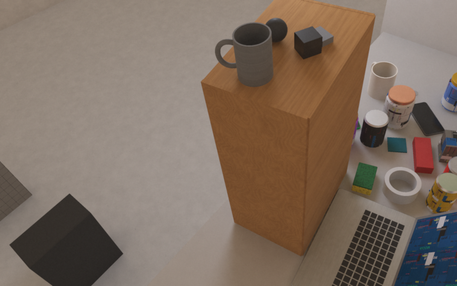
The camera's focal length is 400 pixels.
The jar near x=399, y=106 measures 8.6cm across.
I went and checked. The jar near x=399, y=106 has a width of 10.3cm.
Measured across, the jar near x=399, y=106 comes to 10.3cm.
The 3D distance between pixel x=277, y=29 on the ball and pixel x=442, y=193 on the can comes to 78.7cm.
